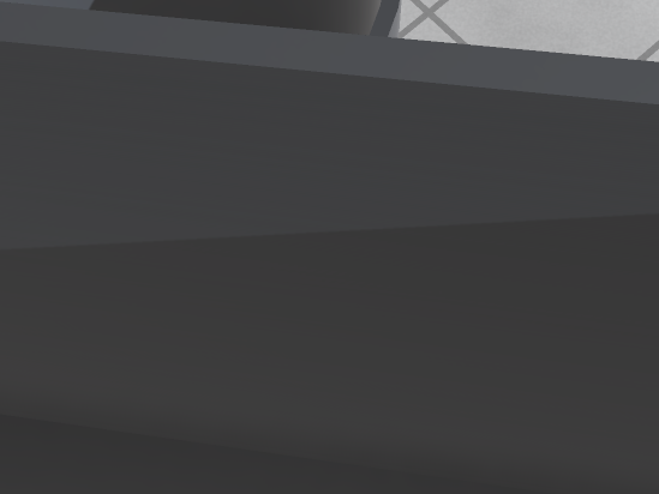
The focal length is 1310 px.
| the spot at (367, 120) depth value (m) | 0.121 |
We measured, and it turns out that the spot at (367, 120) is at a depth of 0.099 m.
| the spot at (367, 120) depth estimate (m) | 0.099 |
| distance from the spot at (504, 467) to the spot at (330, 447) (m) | 0.028 |
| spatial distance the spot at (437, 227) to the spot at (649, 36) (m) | 0.145 |
